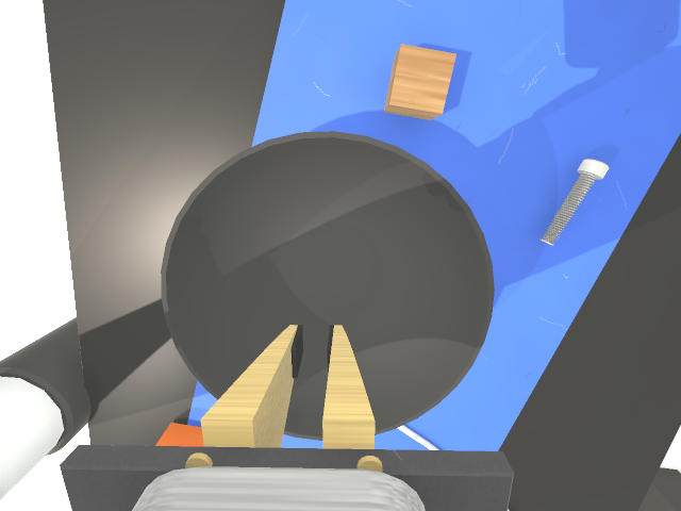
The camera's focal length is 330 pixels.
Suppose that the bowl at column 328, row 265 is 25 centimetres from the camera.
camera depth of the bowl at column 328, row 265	25 centimetres
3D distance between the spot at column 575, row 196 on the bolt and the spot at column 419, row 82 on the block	13 centimetres
